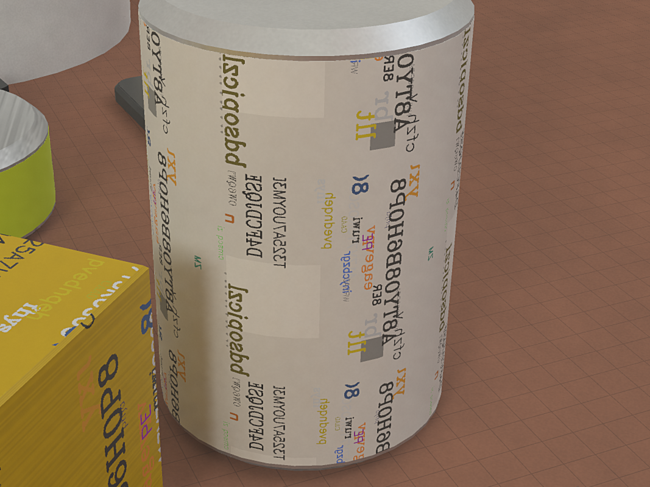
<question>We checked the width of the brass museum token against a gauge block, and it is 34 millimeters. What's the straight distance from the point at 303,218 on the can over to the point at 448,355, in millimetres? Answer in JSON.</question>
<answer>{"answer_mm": 98}</answer>
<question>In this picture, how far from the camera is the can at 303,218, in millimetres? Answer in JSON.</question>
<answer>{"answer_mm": 230}</answer>
